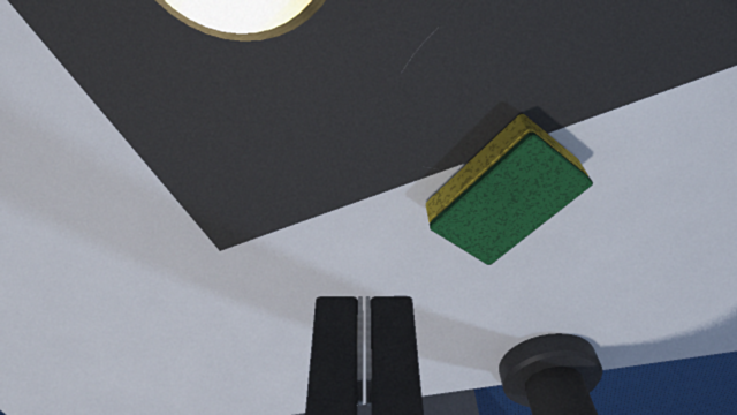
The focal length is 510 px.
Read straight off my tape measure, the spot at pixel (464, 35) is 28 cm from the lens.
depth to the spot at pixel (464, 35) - 28 cm
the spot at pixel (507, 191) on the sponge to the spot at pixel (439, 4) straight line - 11.7 cm
